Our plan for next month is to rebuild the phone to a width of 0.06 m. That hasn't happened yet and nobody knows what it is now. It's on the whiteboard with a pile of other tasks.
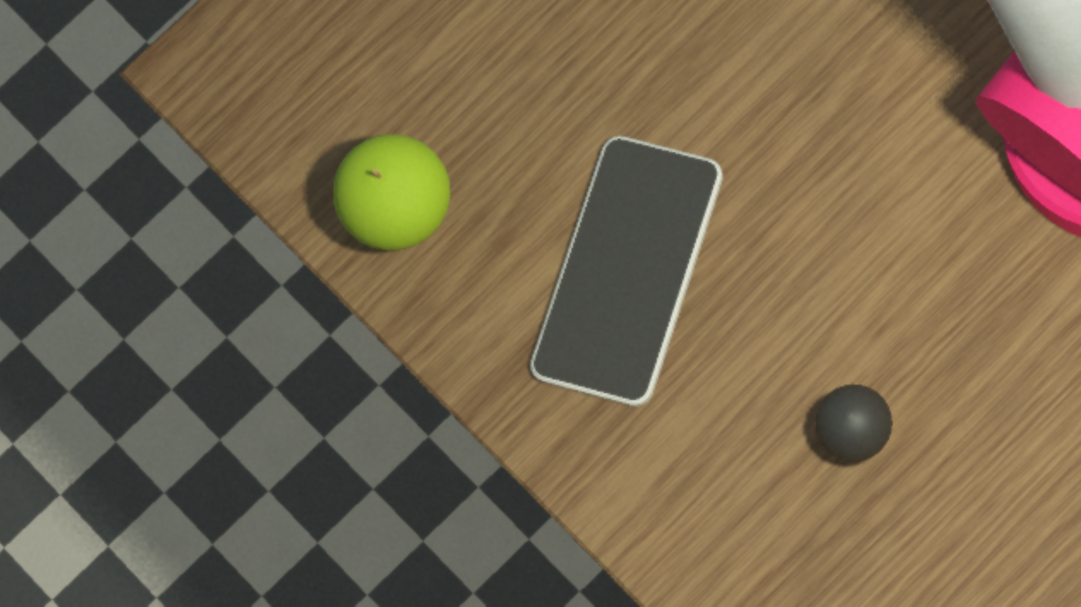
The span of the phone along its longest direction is 0.15 m.
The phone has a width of 0.07 m.
